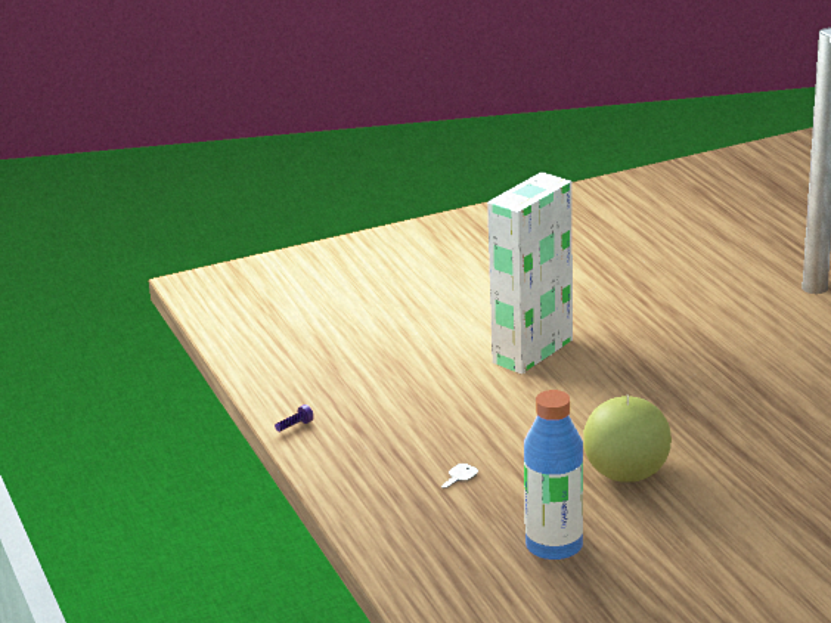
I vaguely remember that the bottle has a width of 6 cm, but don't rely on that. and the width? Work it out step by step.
Distance: about 162.2 cm
Opposite edges: (524, 474), (582, 474)
Apparent span = 582 - 524 = 58 px
Focal length: about 1830 px
True span = distance * apparent span / focal length = 162.2 * 58 / 1830 = 5.1 cm
